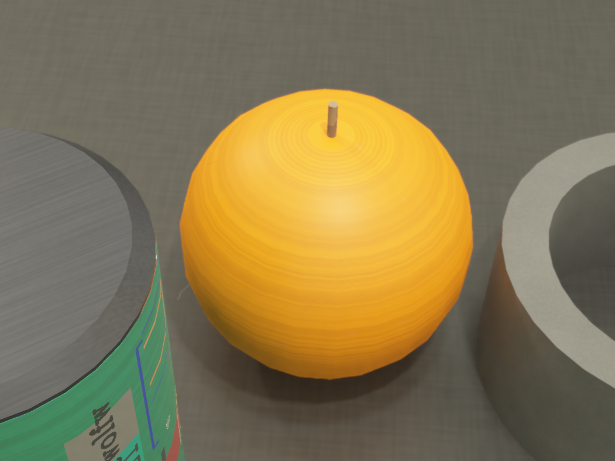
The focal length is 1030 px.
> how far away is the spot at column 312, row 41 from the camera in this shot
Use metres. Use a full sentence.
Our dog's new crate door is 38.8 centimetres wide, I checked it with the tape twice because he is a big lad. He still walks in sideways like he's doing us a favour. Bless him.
The spot at column 312, row 41 sits 0.41 m from the camera.
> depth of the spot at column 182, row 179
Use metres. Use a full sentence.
The z-distance from the camera to the spot at column 182, row 179 is 0.356 m.
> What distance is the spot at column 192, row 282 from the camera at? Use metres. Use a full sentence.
The range from the camera to the spot at column 192, row 282 is 0.278 m.
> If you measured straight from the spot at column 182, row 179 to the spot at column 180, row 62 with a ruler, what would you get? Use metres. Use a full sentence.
From the spot at column 182, row 179 to the spot at column 180, row 62 it is 0.064 m.
